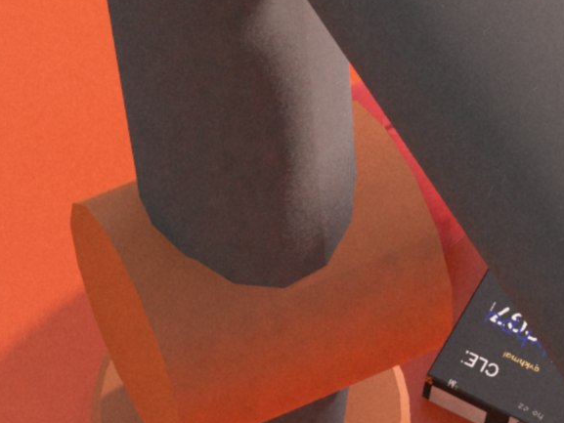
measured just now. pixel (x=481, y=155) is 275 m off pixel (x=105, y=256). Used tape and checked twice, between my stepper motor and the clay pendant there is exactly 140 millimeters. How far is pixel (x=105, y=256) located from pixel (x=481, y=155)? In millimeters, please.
About 275 millimeters, going by the photo. Is 275 m a typo?
